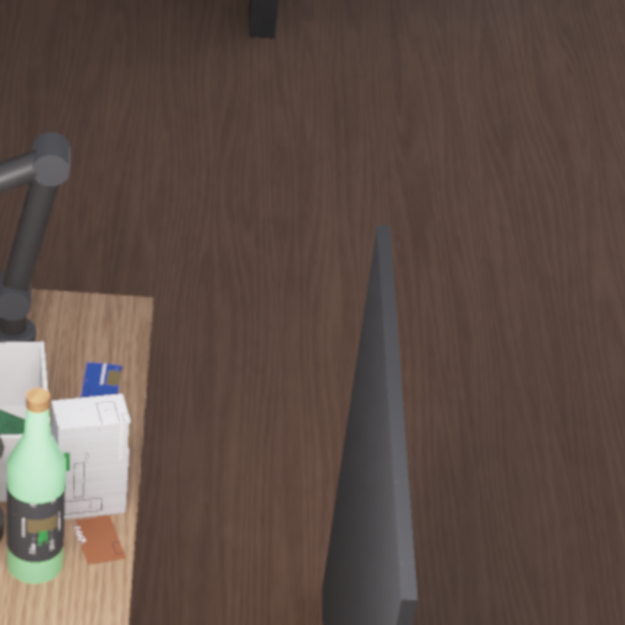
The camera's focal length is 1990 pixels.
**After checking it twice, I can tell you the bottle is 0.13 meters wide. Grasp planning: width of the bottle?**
0.13 meters

